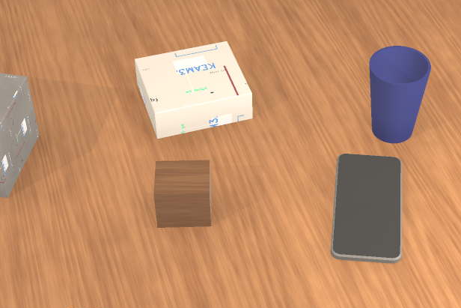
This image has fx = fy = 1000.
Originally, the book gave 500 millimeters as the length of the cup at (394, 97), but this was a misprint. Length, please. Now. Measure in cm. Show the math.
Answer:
Depth ≈ 114.8 cm
Opposite edges: (400, 46), (400, 142)
Apparent span = 142 - 46 = 96 px
Actual span = depth * apparent span / focal length = 114.8 * 96 / 1000 = 11.0 cm
